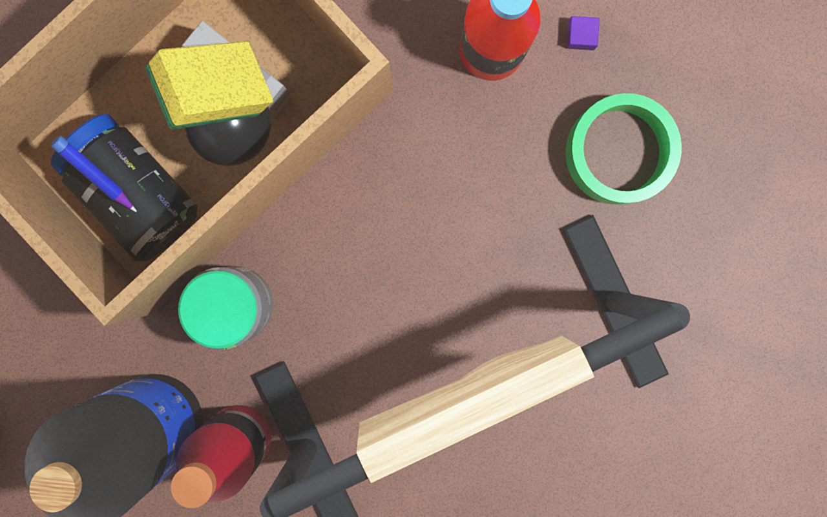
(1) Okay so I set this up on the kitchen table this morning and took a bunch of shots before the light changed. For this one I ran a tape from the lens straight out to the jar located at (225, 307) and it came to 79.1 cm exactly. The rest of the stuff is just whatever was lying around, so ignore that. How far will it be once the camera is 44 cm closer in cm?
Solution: 35.1 cm
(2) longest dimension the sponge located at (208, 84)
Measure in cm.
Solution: about 7 cm
